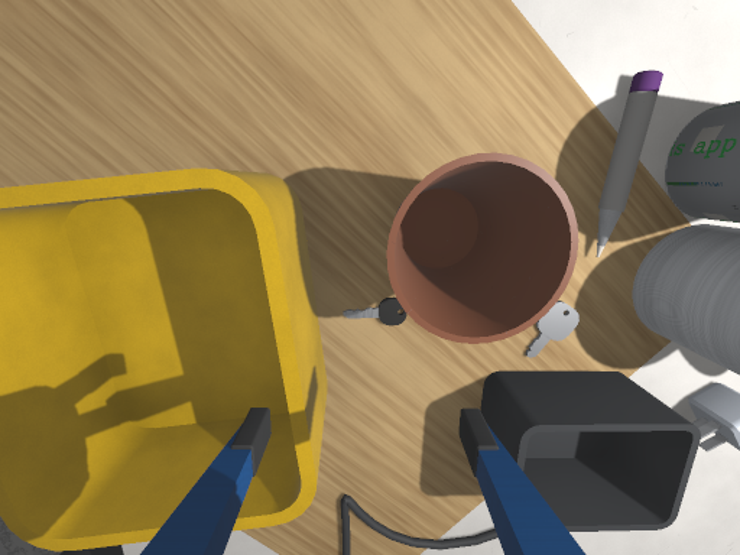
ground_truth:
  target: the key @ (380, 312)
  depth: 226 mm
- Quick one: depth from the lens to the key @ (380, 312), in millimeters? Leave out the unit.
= 226
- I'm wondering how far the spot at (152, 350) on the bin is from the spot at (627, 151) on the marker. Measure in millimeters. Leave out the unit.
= 296
